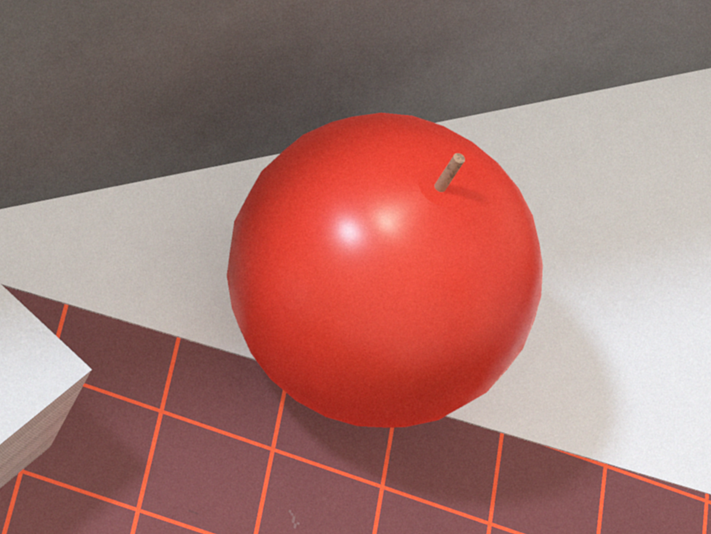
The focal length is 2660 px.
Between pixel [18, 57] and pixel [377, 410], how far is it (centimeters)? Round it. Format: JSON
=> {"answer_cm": 10}
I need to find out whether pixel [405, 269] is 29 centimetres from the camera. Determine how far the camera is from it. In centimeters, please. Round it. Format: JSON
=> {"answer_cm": 53}
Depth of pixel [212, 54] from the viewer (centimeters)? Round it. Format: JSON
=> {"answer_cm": 56}
